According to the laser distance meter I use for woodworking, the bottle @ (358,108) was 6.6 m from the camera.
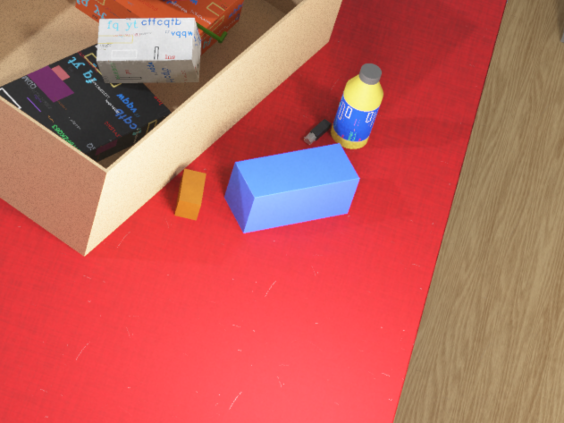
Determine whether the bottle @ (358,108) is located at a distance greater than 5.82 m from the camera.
yes
